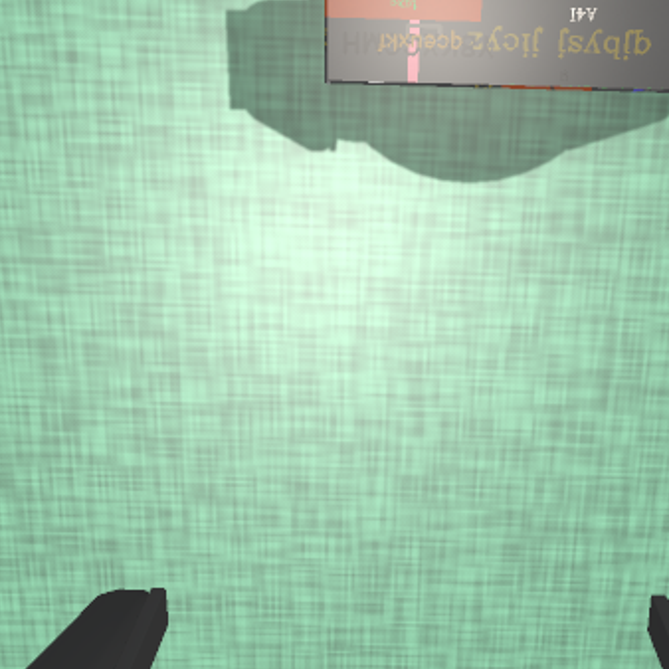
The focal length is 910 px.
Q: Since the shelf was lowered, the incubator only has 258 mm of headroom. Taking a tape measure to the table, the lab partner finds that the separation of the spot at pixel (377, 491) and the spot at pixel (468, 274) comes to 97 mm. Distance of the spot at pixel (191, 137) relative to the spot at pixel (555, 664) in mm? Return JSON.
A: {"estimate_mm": 265}
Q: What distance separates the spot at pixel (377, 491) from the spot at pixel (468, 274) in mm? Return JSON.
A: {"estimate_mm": 97}
